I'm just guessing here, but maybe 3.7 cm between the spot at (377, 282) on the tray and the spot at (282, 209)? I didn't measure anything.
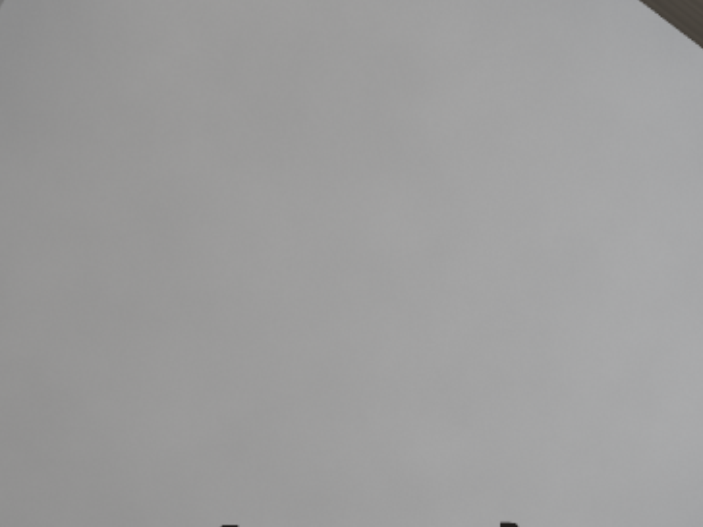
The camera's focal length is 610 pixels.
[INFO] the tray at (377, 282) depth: 15.4 cm
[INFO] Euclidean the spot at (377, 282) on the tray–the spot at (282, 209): 3 cm
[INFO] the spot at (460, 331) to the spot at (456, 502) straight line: 4.8 cm
